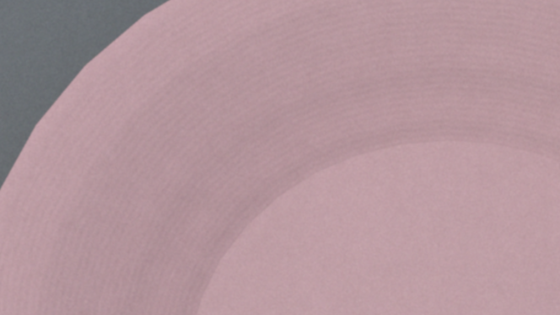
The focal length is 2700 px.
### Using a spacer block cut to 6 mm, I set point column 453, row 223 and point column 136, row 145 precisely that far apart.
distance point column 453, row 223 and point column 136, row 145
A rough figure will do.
That 6 mm doesn't fit this picture. I'd estimate 6 cm.

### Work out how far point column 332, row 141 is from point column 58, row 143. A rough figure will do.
5 cm.

